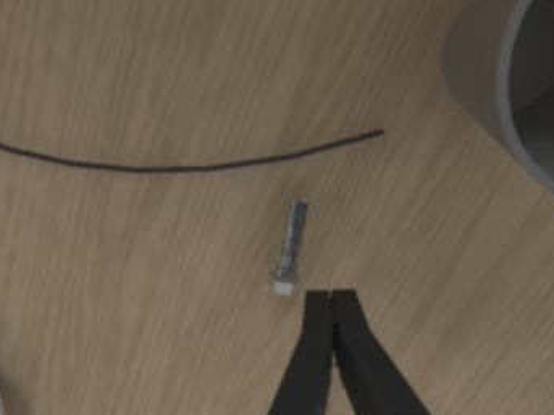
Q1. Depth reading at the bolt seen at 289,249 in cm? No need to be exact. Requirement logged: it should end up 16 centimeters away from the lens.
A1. 21

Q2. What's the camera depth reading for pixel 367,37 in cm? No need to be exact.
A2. 18

